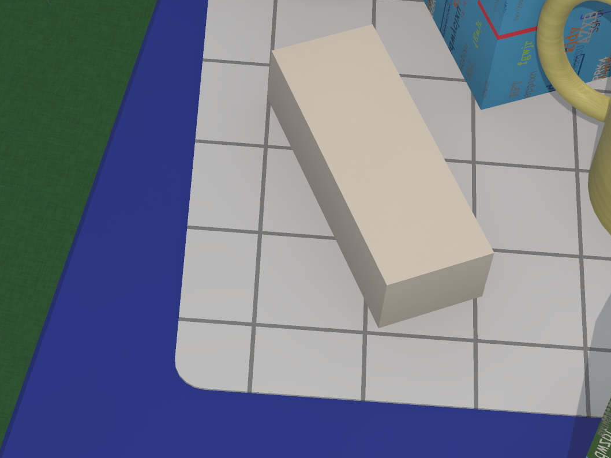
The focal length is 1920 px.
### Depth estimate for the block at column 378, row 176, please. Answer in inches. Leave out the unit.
27.2

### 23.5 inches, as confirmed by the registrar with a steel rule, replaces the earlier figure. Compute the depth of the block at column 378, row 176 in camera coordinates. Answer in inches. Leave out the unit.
23.5

